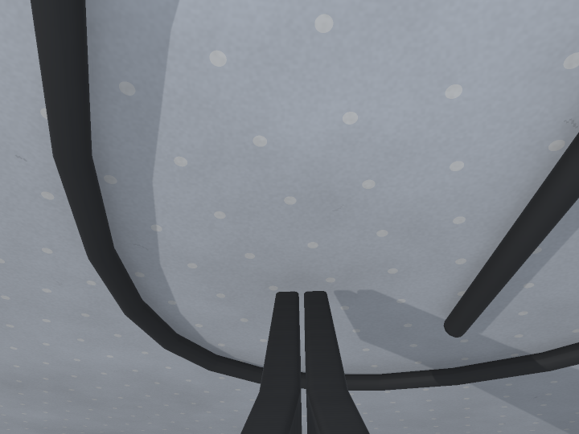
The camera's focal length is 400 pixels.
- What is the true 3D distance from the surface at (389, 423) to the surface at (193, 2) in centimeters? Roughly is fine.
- 20 centimetres.
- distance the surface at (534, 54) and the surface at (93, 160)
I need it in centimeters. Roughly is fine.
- 7 centimetres.
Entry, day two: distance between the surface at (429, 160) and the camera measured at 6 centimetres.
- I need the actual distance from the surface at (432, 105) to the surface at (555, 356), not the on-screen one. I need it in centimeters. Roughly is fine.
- 9 centimetres.
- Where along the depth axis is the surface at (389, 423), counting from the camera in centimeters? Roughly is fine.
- 18 centimetres.
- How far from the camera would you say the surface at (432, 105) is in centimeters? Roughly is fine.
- 5 centimetres.
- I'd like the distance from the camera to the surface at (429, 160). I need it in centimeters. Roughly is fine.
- 6 centimetres.
